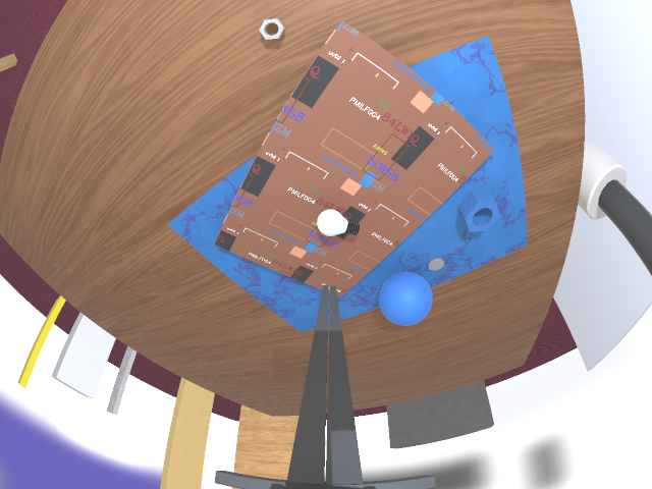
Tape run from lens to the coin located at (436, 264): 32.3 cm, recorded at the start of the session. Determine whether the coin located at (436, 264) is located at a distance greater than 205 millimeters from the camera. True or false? True.
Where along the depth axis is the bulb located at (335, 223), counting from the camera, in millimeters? 235 millimeters.
